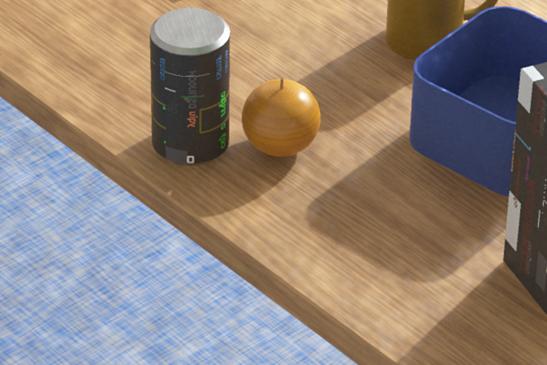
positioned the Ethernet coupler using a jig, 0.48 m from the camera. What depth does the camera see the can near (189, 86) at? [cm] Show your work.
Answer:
Actual size ~ 13.3 cm
Edge pixels: (189, 8), (189, 165)
Apparent size = 165 - 8 = 157 px
Focal length ~ 2430 px
Depth = focal length * actual size / apparent size = 2430 * 13.3 / 157 = 205.9 cm
